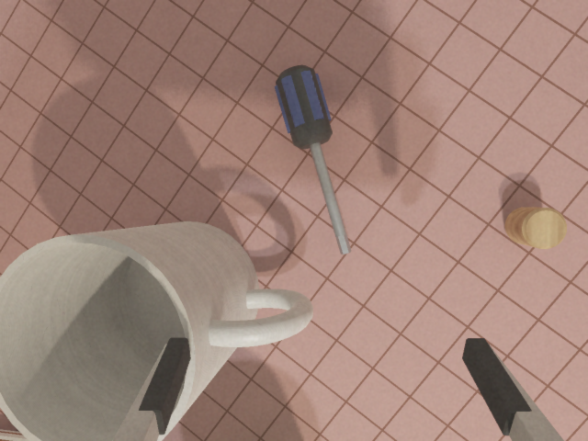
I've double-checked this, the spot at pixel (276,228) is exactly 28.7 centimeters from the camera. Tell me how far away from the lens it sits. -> 28.7 centimeters
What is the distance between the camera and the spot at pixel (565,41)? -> 25.3 centimeters
